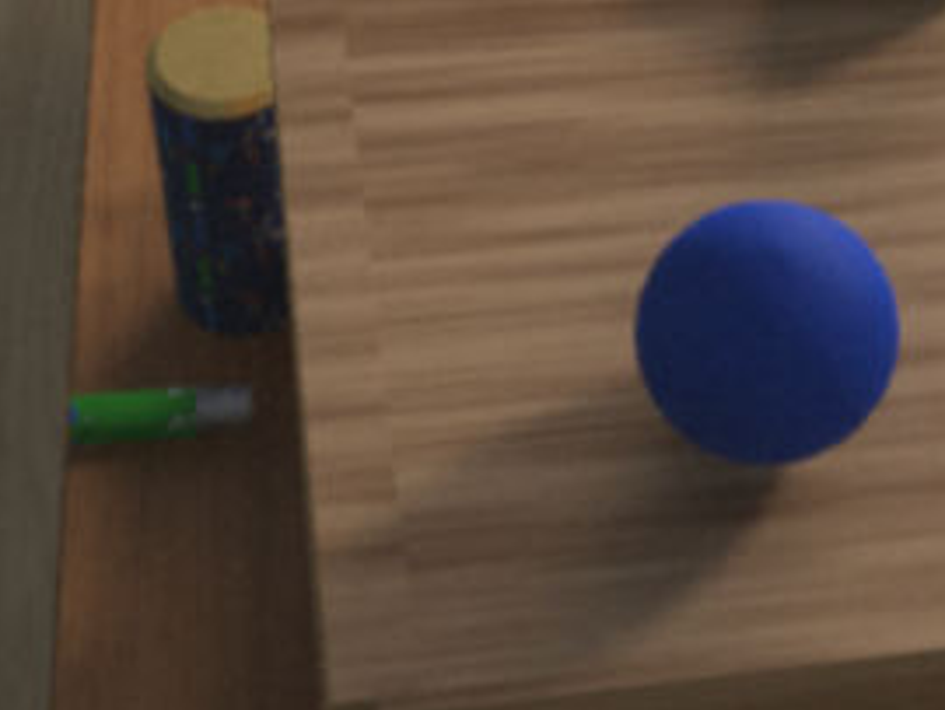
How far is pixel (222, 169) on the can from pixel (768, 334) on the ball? 450 mm
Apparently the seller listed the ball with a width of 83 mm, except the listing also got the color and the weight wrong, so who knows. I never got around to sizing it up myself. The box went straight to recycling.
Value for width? 47 mm
